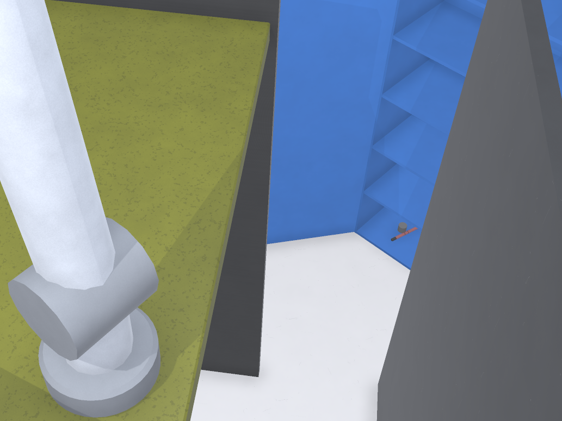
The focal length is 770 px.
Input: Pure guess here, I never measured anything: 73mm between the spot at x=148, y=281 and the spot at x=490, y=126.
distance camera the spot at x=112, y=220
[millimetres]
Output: 546mm.
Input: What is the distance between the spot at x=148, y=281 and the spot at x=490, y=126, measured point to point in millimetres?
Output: 461mm.
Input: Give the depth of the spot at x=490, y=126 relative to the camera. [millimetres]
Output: 842mm.
